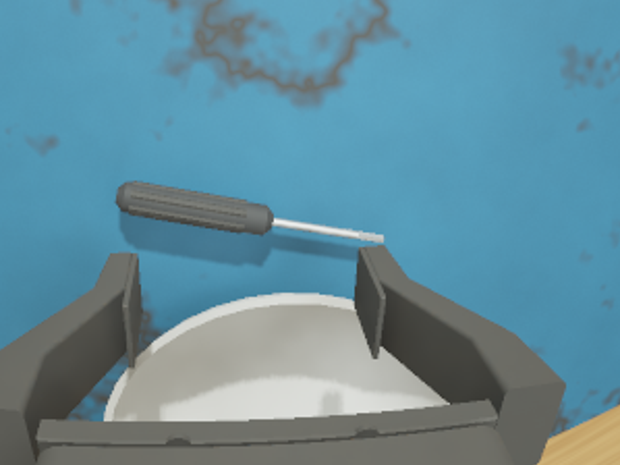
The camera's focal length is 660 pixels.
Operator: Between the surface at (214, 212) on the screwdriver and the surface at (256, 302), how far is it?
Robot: 3.3 centimetres
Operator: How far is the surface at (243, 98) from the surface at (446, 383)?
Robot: 11.5 centimetres
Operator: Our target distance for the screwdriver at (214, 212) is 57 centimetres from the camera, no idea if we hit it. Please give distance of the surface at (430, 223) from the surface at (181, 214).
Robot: 9.3 centimetres
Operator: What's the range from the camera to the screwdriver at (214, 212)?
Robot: 22.1 centimetres
